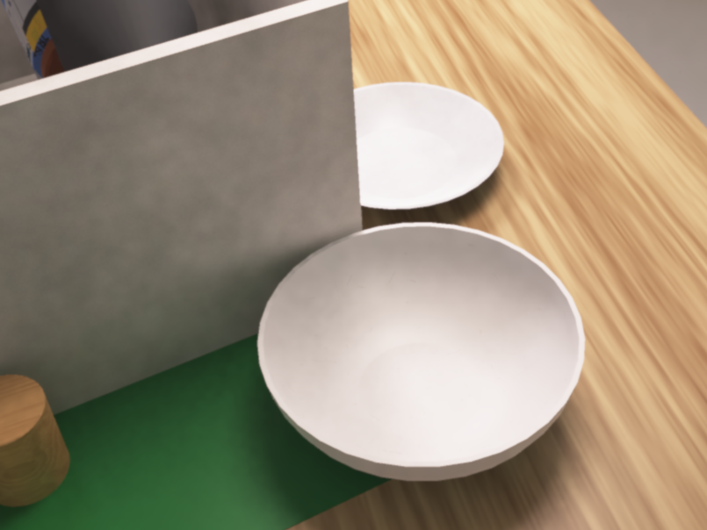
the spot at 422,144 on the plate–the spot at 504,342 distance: 22 cm.
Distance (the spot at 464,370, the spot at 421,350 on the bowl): 3 cm.
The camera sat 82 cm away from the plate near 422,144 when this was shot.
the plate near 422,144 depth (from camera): 82 cm.
